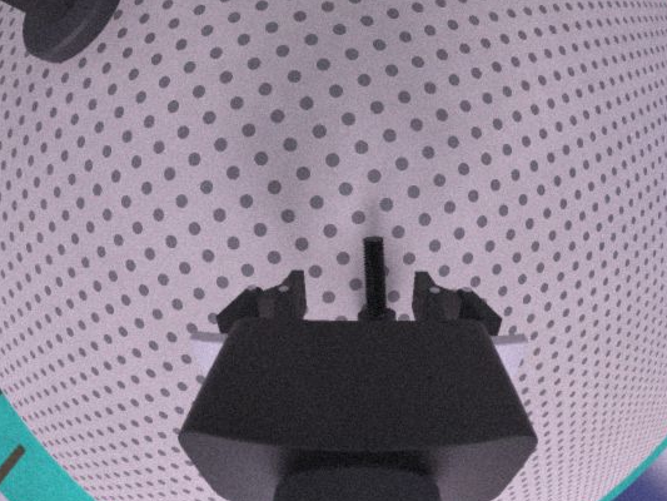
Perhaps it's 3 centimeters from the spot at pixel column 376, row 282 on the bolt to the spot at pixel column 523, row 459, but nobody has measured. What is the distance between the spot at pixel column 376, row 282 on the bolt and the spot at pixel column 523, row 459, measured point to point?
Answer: 12 centimeters.
